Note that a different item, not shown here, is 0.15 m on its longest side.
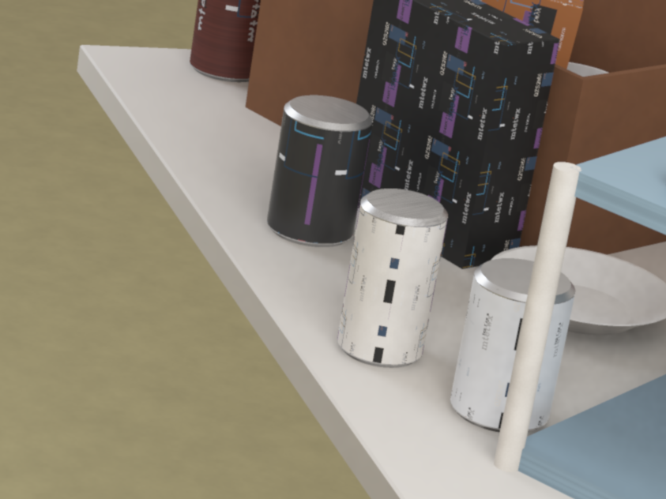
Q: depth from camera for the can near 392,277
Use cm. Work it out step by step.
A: Actual size ≈ 6.5 cm
Endpoints: (348, 270), (435, 285)
Size in pixels = √((435 - 348)² + (285 - 270)²) = 88 px
Focal length ≈ 2480 px
Distance = focal length · actual size / size in pixels = 2480 · 6.5 / 88 = 183.2 cm
